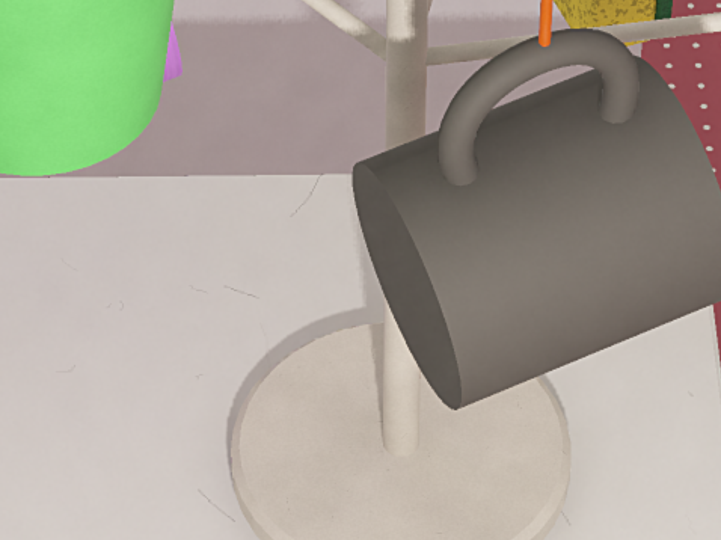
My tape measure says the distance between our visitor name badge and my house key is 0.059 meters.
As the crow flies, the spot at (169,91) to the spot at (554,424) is 0.467 meters.
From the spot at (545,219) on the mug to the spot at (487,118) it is 0.039 meters.
